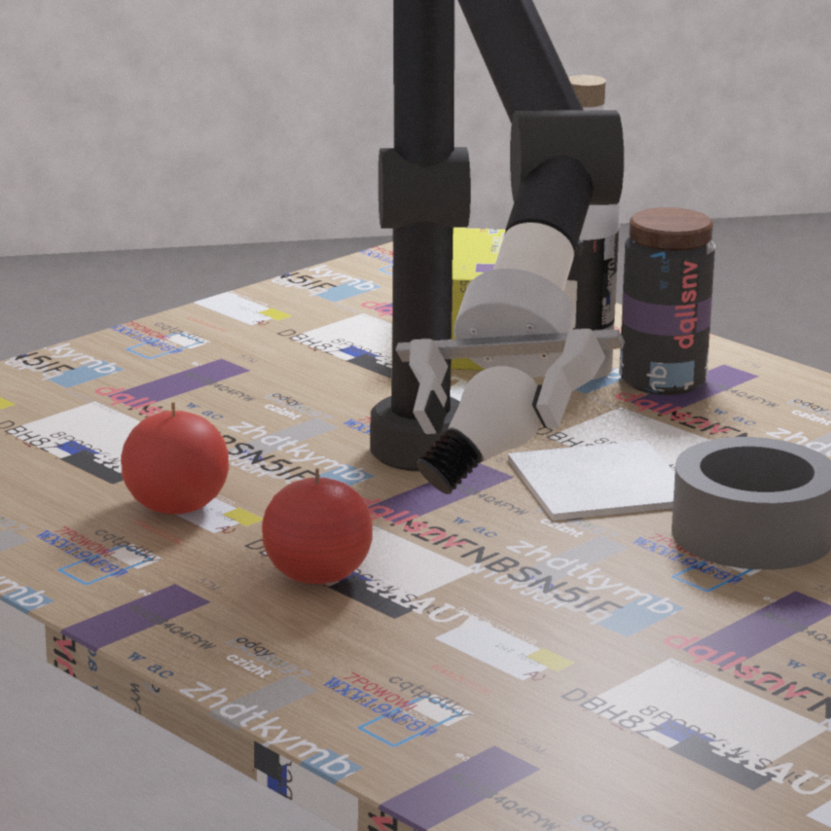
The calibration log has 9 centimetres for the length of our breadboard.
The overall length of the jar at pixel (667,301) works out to 14 centimetres.
